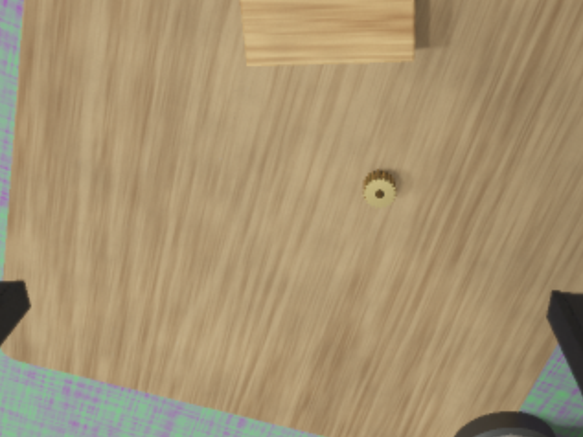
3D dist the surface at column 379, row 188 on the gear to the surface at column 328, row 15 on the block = 11.4 cm.
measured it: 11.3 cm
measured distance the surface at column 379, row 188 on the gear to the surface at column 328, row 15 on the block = 11.3 cm.
